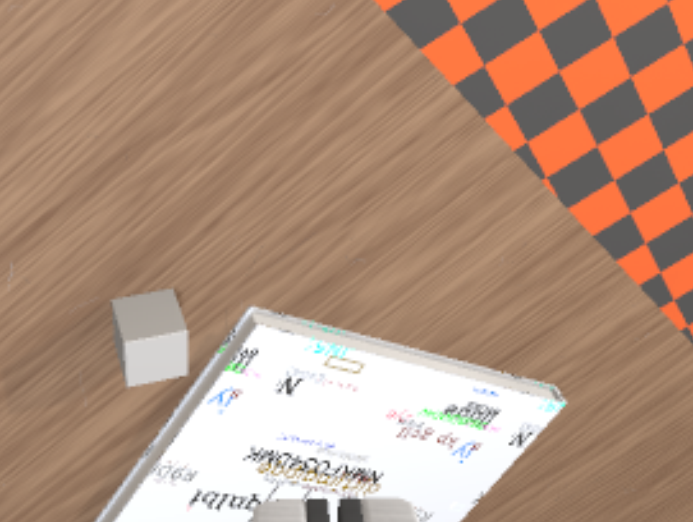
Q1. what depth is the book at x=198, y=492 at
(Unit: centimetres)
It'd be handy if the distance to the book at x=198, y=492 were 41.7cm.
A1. 45.4cm

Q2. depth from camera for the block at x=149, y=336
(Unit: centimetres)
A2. 37.9cm

